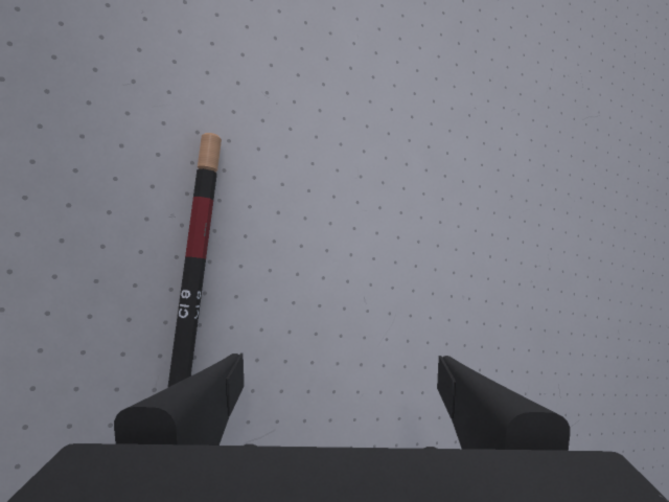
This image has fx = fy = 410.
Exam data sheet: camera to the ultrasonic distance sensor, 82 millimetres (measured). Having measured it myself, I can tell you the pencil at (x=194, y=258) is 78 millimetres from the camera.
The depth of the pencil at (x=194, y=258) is 78 millimetres.
